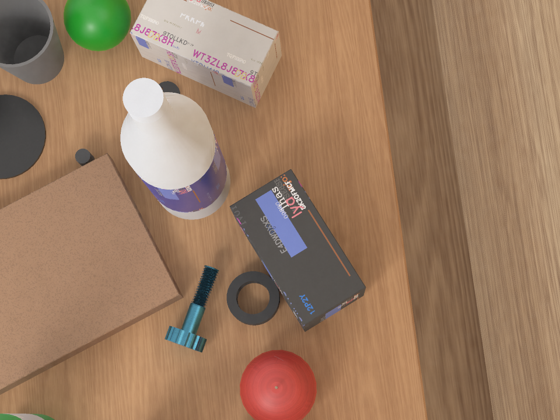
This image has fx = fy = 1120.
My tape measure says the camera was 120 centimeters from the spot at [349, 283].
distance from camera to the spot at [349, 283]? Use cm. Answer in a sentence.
The depth is 120 centimeters.
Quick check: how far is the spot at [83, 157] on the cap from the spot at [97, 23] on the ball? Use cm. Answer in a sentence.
I get 15.6 centimeters.
